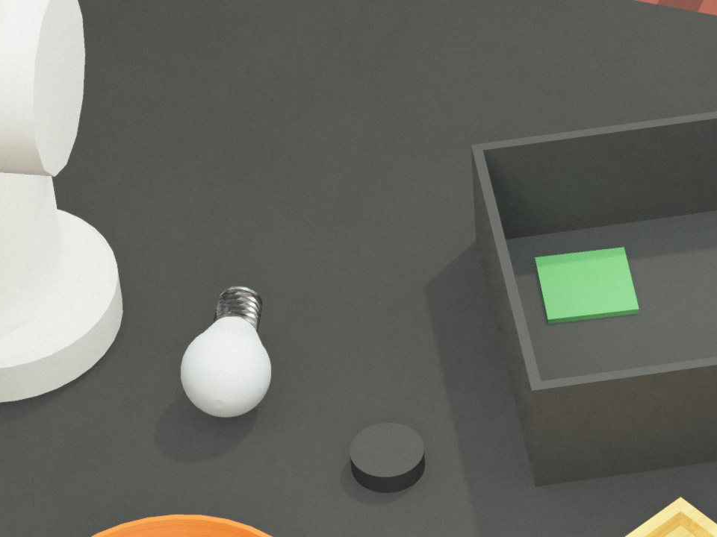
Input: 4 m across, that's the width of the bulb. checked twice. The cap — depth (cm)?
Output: 178 cm
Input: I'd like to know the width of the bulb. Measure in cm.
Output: I think there's been a mix-up: it looks like 4 cm, not 4 m.
